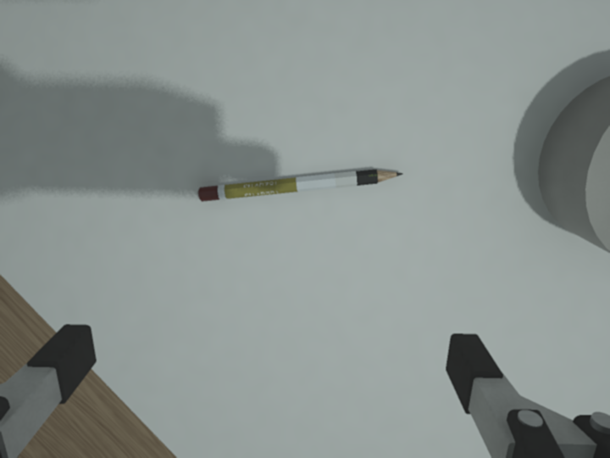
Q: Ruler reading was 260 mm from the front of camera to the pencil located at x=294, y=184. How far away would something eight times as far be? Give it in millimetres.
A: Going by the figure you gave, it's 2080 mm.
